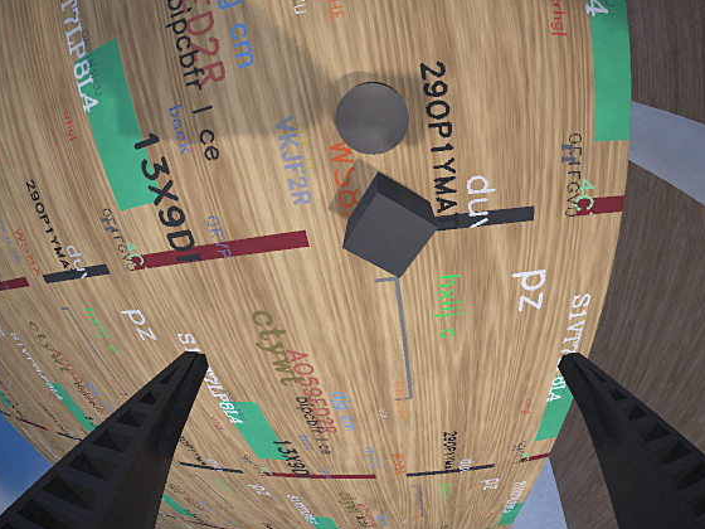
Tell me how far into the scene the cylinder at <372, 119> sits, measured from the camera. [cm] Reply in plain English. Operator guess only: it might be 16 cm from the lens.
The z-distance from the camera to the cylinder at <372, 119> is 16.5 cm.
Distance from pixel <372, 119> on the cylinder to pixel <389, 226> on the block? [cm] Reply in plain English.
A string stretched from pixel <389, 226> on the block to pixel <372, 119> on the cylinder would measure 5.3 cm.
